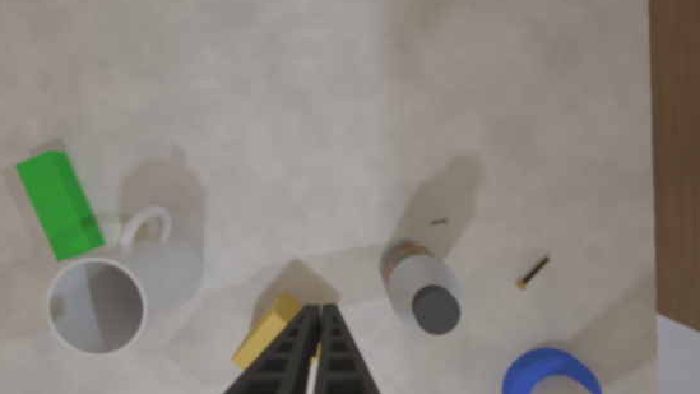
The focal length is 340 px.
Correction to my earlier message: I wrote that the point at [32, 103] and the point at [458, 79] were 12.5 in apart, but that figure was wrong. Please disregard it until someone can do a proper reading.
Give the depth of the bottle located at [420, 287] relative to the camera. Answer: 9.6 in
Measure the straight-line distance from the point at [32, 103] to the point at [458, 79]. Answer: 16.7 in
